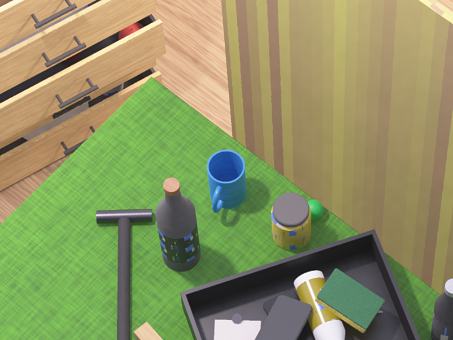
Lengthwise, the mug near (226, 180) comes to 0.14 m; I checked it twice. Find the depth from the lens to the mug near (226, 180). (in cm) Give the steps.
Actual size = 14.0 cm (as stated)
Opposite edges: (224, 150), (230, 208)
Size in pixels = sqrt((230 - 224)^2 + (208 - 150)^2) = 58 px
Focal length ≈ 1990 px
Depth = focal length * actual size / size in pixels = 1990 * 14.0 / 58 = 480.3 cm
